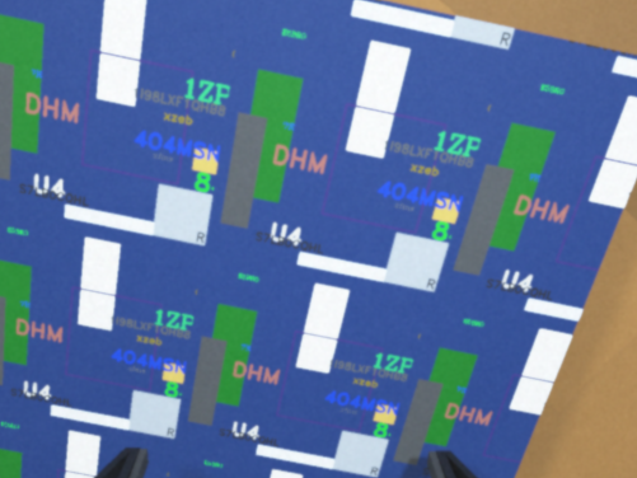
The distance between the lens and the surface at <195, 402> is 5.6 in.
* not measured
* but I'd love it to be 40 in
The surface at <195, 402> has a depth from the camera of 5.6 in.
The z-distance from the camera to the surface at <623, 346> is 5.8 in.
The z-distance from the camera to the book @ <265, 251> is 5.1 in.
